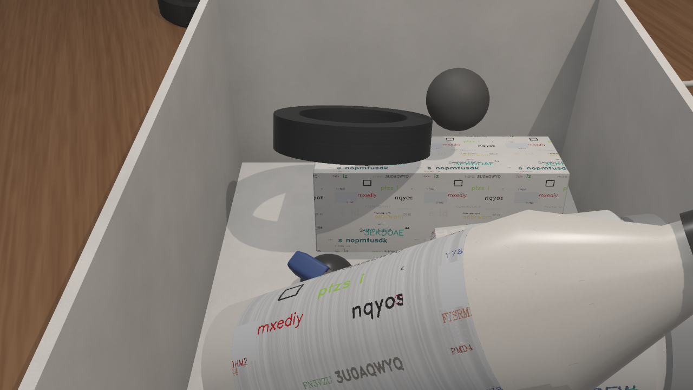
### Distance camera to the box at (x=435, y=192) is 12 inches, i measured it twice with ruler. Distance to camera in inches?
The box at (x=435, y=192) is at a depth of 12 inches.

